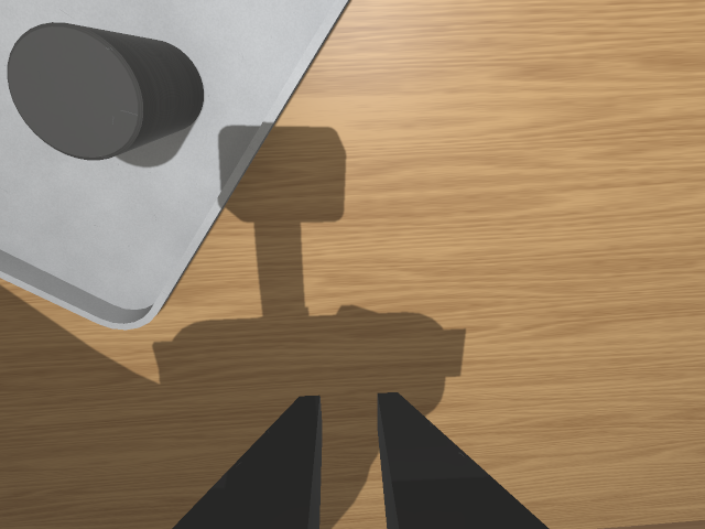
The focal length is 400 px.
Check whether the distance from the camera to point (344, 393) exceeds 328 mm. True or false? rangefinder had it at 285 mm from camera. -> False
